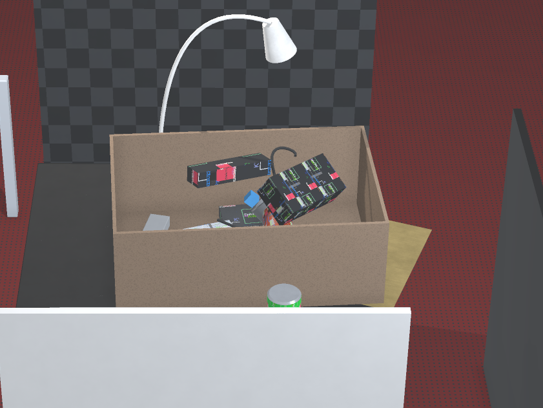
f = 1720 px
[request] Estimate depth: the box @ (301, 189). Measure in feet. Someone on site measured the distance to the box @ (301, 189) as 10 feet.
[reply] 10 feet
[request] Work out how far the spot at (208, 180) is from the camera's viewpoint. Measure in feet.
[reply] 10.2 feet
